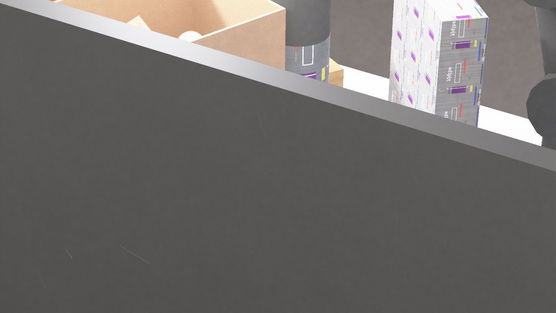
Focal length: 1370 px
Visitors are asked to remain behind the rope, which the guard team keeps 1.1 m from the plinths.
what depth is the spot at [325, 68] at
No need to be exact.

around 1.82 m

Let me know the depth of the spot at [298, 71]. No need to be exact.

around 1.8 m

